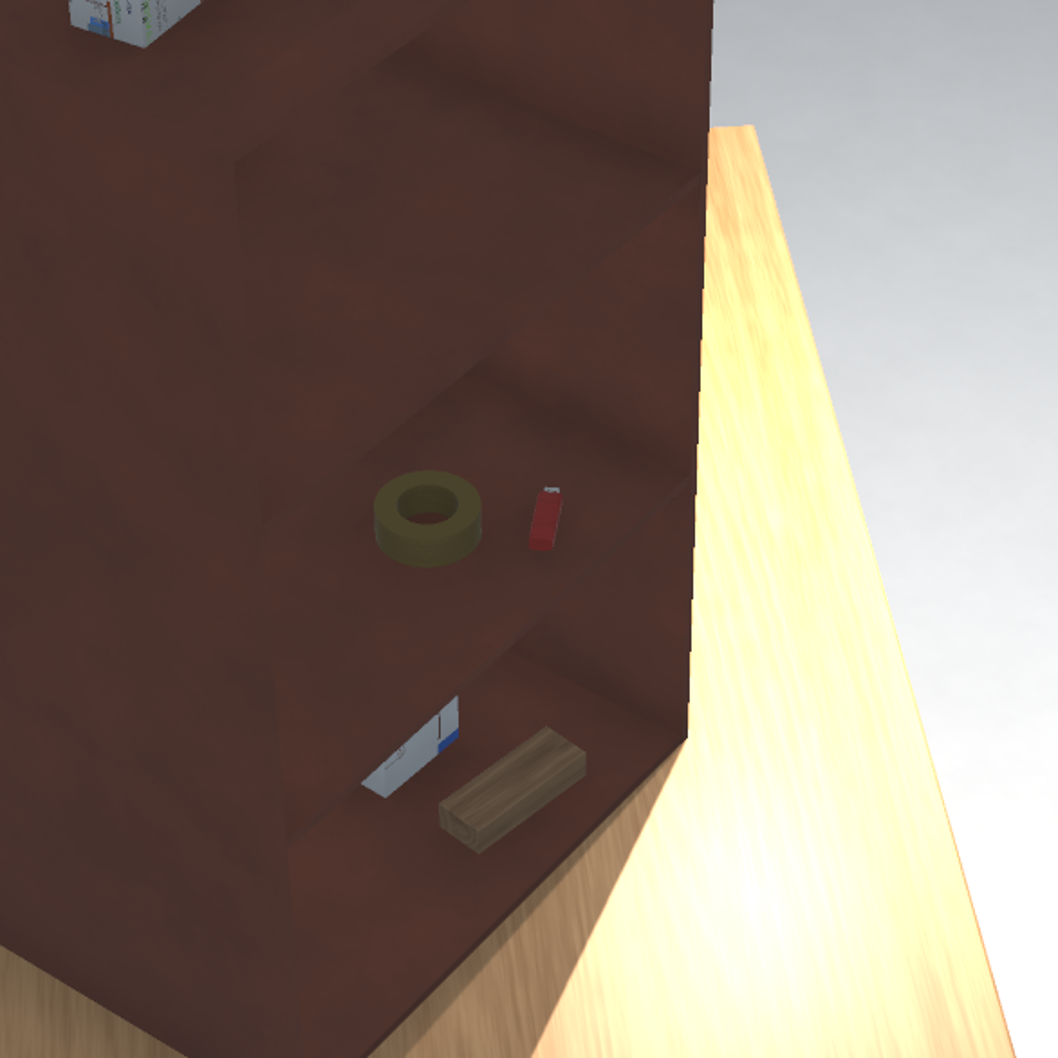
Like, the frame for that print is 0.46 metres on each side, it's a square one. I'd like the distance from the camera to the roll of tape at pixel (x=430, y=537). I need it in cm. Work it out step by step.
True size ≈ 5.4 cm
Opposite edges: (374, 519), (481, 519)
Apparent size = 481 - 374 = 107 px
Focal length ≈ 3210 px
Depth = focal length · true size / apparent size = 3210 · 5.4 / 107 = 162.0 cm
